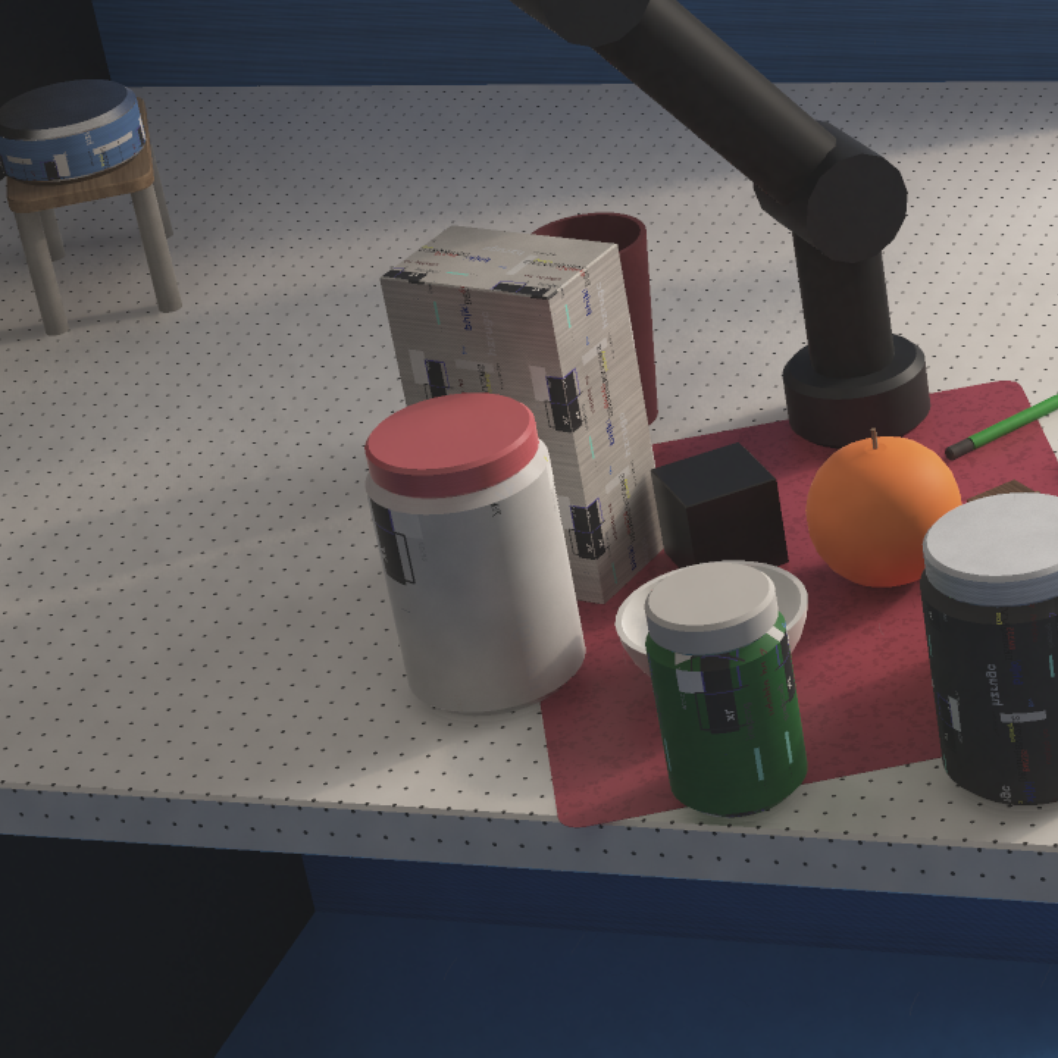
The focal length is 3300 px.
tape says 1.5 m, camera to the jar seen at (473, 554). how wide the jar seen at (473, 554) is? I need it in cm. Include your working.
Distance = 150.0 cm (from the question)
Edge pixels: (384, 572), (564, 536)
Size in pixels = √((564 - 384)² + (572 - 536)²) = 184 px
Physical size = distance × size in pixels / focal length = 150.0 × 184 / 3300 = 8.4 cm
